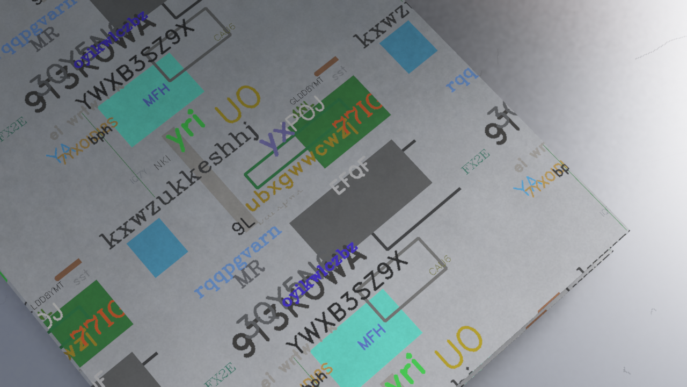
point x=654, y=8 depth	0.471 metres
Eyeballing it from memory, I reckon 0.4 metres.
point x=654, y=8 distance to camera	0.471 metres
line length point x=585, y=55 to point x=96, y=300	0.203 metres
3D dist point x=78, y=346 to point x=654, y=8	0.249 metres
